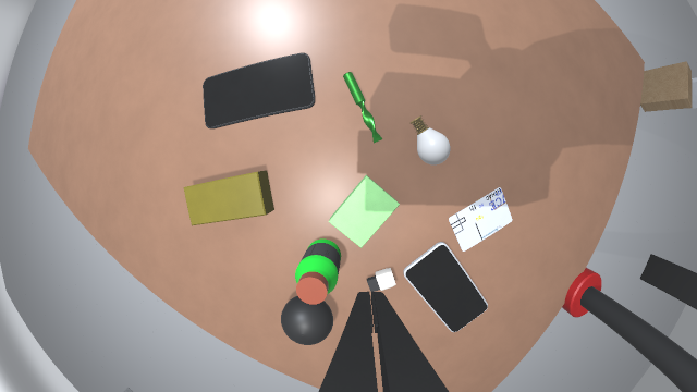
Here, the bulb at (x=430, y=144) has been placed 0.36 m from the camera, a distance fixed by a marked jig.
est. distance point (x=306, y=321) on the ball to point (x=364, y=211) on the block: 0.19 m.
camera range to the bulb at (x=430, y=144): 0.36 m.
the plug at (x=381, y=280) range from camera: 0.416 m.
